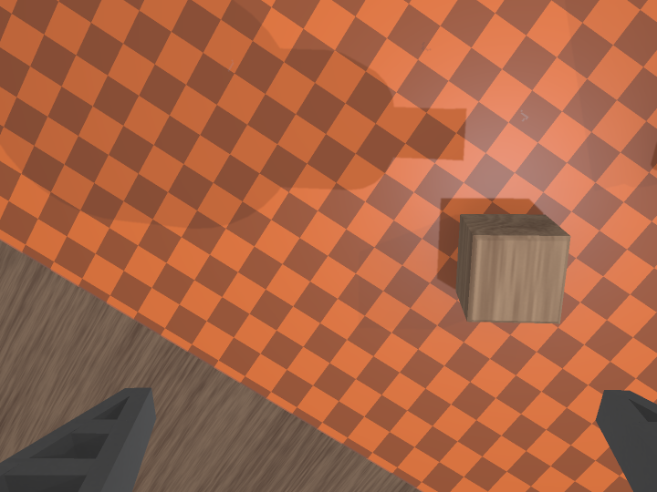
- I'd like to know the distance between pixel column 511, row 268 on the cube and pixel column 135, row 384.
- 1320 mm
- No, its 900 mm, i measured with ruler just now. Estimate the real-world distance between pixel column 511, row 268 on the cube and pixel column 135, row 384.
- 900 mm
